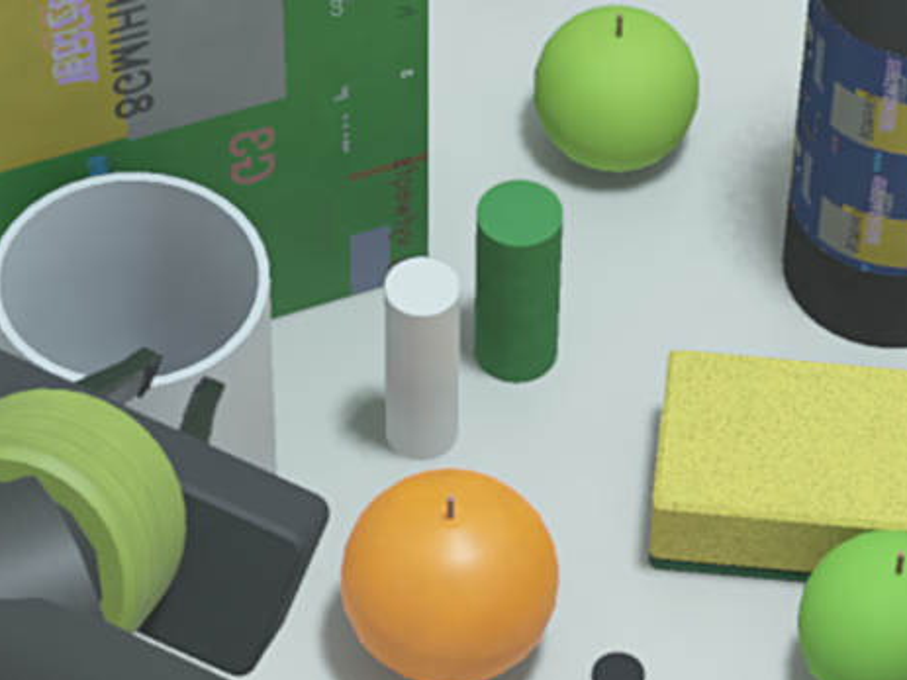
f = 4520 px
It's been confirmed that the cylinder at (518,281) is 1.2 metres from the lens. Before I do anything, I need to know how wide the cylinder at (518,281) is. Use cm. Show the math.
Distance from the camera = 120.0 cm (from the question)
Endpoints: (474, 280), (558, 283)
Size in pixels = sqrt((558 - 474)^2 + (283 - 280)^2) = 84 px
Physical size = distance from the camera * size in pixels / focal length = 120.0 * 84 / 4520 = 2.2 cm
